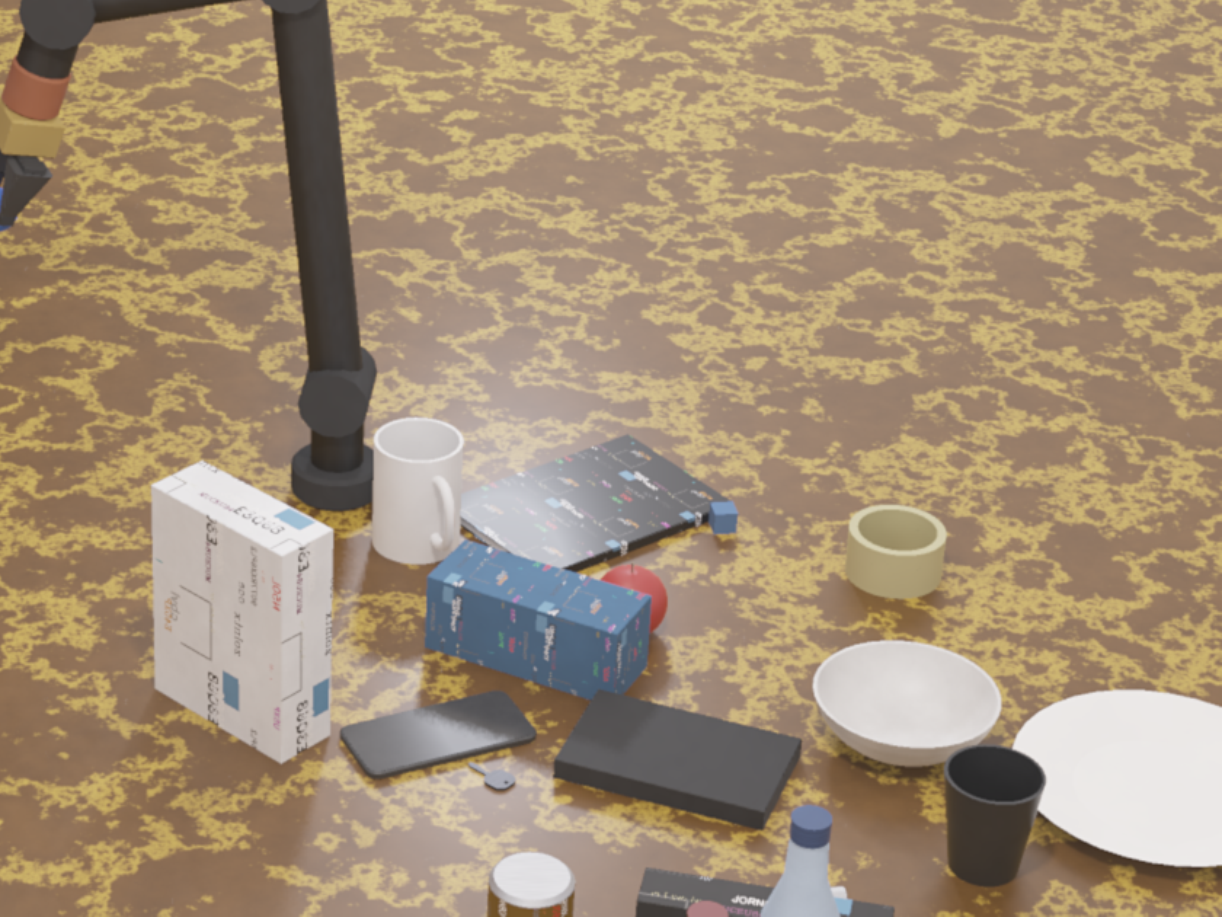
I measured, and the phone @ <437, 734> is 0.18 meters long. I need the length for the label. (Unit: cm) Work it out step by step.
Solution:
Actual span = 18.0 cm (given)
Answer: 18.0 cm
